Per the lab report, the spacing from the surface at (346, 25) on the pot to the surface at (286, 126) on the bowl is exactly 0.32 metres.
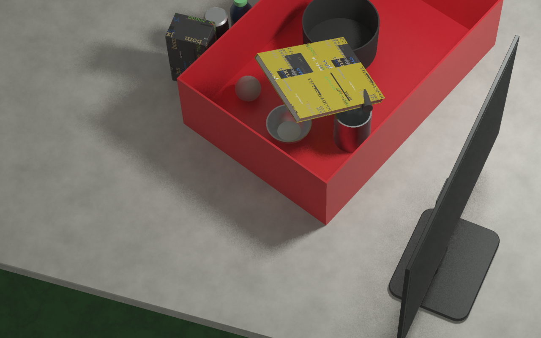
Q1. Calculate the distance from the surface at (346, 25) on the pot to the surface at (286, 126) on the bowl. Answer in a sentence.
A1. It's 0.32 metres, as stated.

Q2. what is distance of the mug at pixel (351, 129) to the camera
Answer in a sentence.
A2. The camera is 2.93 metres from the mug at pixel (351, 129).

